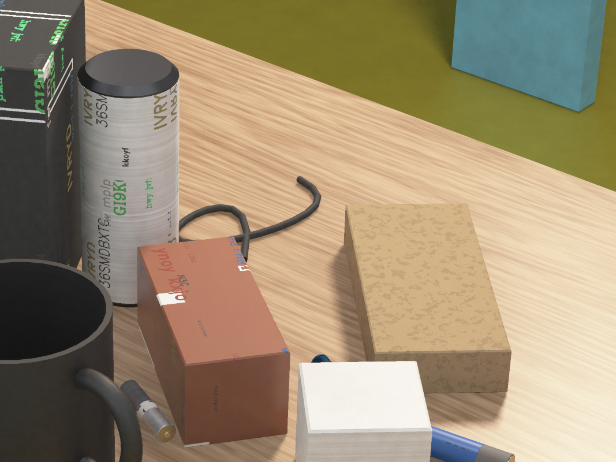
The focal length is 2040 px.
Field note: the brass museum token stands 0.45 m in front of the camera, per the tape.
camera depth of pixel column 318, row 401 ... 0.942 m
